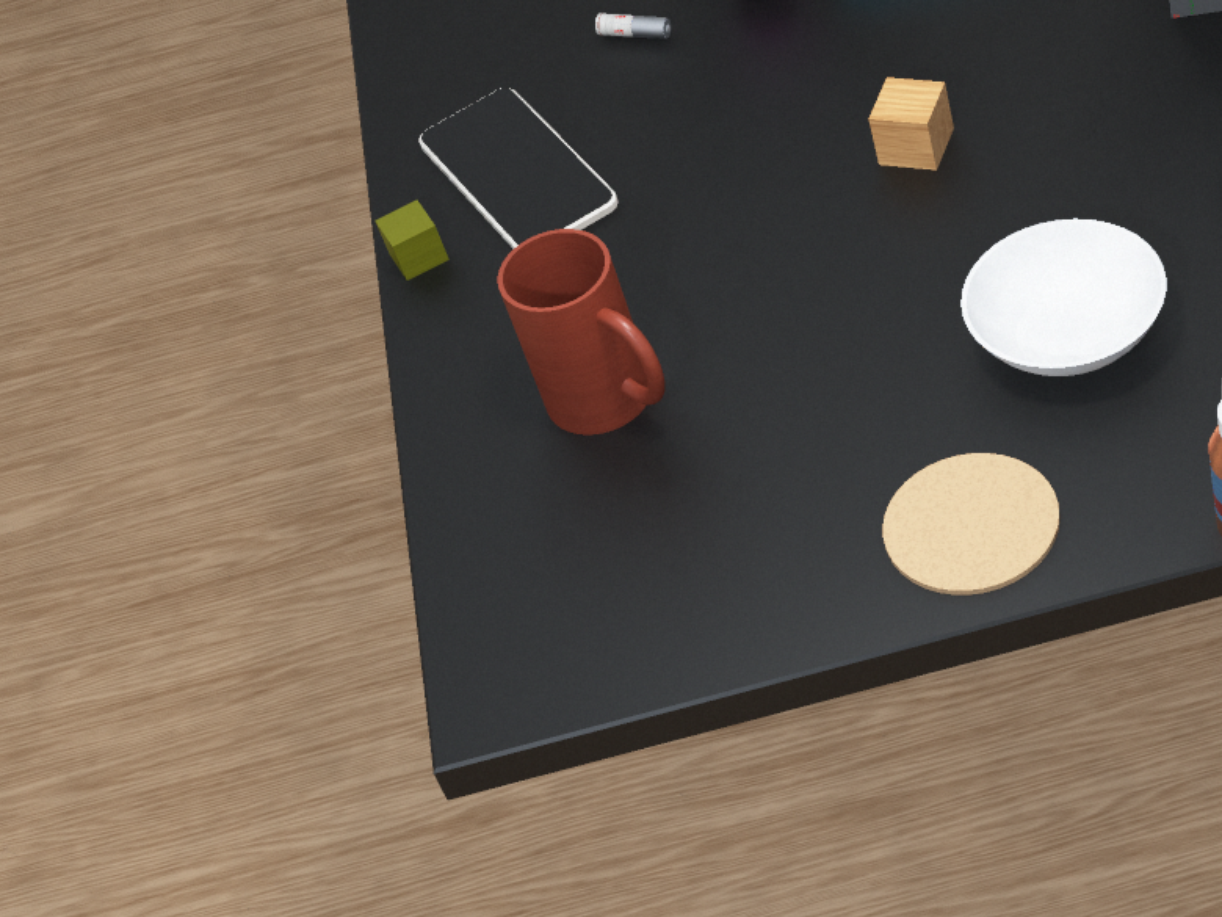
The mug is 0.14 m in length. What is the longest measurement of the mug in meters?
0.14 m
